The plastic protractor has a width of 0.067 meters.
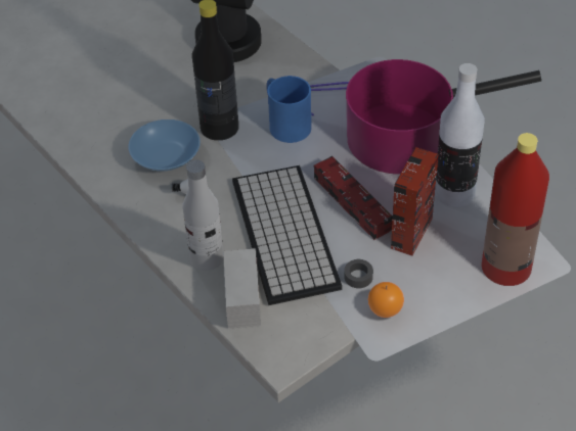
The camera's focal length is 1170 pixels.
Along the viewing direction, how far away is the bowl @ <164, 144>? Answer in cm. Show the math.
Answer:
Real size ≈ 13.2 cm
Opposite edges: (129, 145), (198, 145)
Size in the image = 198 - 129 = 69 px
Depth = focal length * real size / size in the image = 1170 * 13.2 / 69 = 223.8 cm
